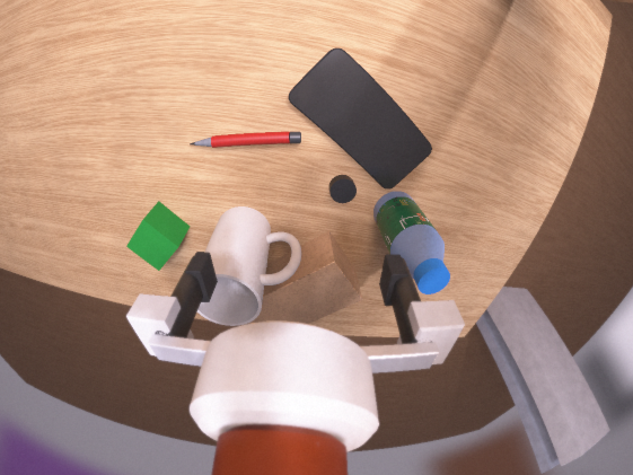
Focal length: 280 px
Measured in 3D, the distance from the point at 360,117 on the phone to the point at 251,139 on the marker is 107 millimeters.
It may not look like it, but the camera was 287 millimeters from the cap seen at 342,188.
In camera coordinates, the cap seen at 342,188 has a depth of 287 millimeters.
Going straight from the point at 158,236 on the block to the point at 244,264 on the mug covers 119 millimeters.
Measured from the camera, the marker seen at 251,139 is 253 millimeters away.
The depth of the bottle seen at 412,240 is 234 millimeters.
